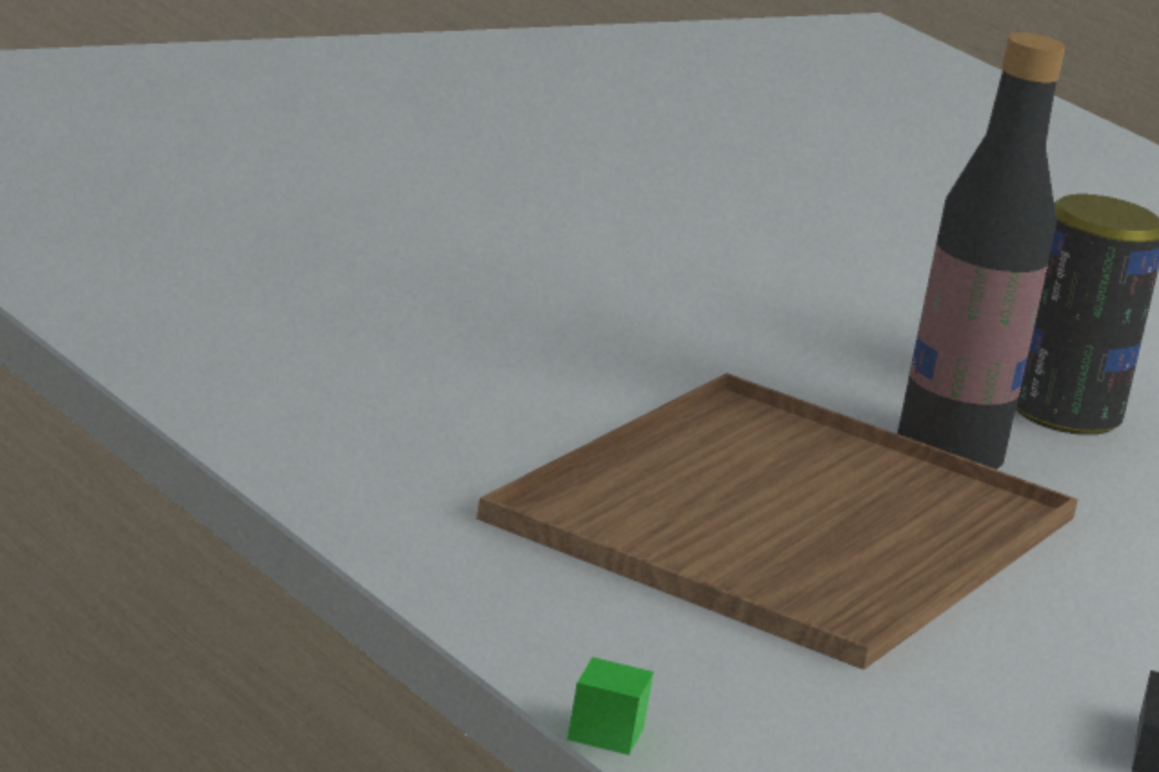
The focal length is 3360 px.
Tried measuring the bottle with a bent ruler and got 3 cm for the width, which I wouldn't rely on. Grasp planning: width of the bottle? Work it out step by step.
Distance ≈ 175.3 cm
Opposite edges: (937, 234), (1047, 258)
Apparent span = √((1047 - 937)² + (258 - 234)²) = 113 px
Physical span = distance × apparent span / focal length = 175.3 × 113 / 3360 = 5.9 cm
